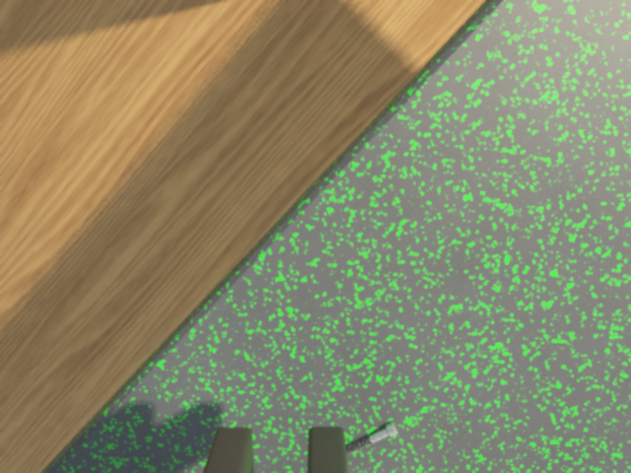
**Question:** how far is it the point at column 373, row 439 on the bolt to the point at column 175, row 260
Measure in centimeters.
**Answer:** 86.3 cm

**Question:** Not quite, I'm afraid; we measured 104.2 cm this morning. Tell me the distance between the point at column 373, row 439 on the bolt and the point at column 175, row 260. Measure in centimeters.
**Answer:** 104.2 cm

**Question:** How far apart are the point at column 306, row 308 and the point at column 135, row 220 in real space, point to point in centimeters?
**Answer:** 105.3 cm

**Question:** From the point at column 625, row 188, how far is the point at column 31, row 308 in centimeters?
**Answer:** 133 cm

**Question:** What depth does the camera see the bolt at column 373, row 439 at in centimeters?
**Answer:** 24.2 cm

